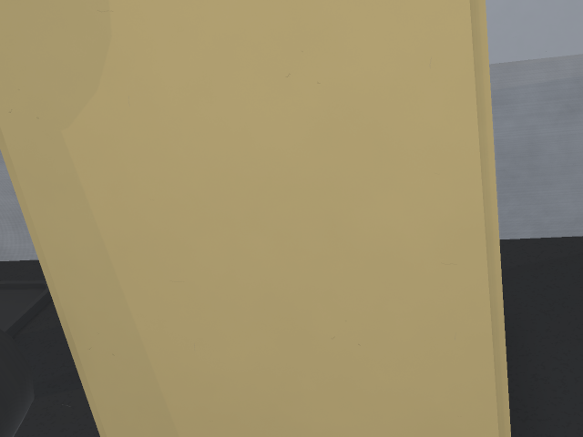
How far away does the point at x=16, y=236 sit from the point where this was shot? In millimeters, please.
~1312 millimetres
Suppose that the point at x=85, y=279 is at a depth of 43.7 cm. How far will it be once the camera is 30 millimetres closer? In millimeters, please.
407 millimetres
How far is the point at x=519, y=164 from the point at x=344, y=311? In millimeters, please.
~704 millimetres
